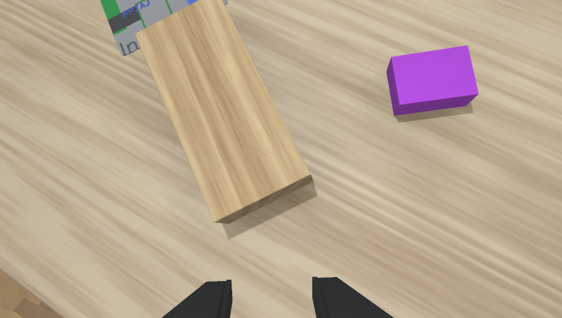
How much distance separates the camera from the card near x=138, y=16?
0.266 m
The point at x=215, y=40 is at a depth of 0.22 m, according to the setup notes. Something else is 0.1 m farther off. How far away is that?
0.32 m
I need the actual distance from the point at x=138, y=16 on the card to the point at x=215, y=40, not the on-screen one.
0.085 m
